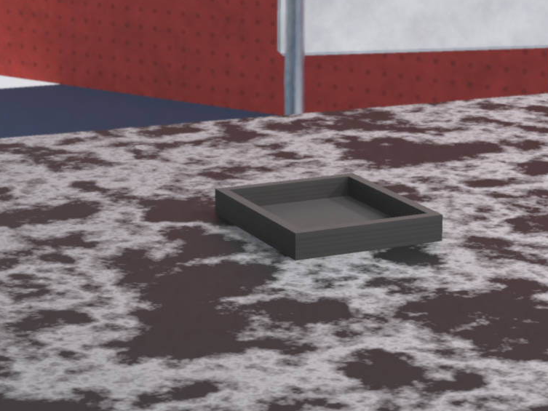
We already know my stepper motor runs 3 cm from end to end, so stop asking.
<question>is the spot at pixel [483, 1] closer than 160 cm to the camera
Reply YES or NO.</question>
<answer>NO</answer>
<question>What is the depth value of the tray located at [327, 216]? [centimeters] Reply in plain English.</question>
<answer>Its depth is about 98.5 cm.</answer>
